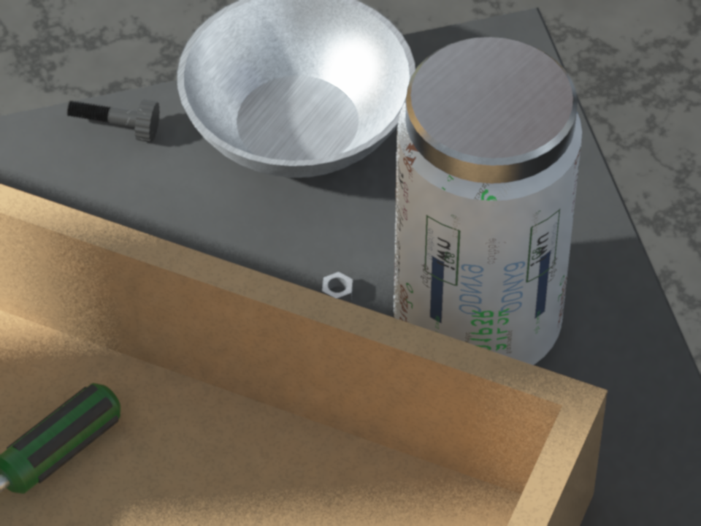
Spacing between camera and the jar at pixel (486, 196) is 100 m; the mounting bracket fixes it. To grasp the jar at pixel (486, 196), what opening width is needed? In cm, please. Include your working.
100 m can't be right, so I'll go by the picture.
Distance from the camera ≈ 104.6 cm
Edge pixels: (397, 188), (573, 207)
Apparent size = √((573 − 397)² + (207 − 188)²) = 177 px
Focal length ≈ 2570 px
Physical size = distance from the camera × apparent size ÷ focal length = 104.6 × 177 ÷ 2570 = 7.2 cm
